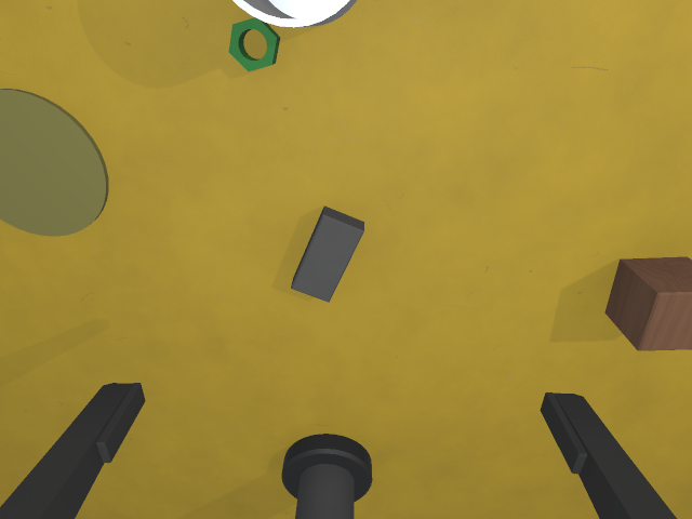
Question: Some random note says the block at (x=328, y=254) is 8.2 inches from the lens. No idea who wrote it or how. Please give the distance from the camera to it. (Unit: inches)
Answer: 12.2

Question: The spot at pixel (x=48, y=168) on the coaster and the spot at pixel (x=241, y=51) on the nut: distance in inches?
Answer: 6.3

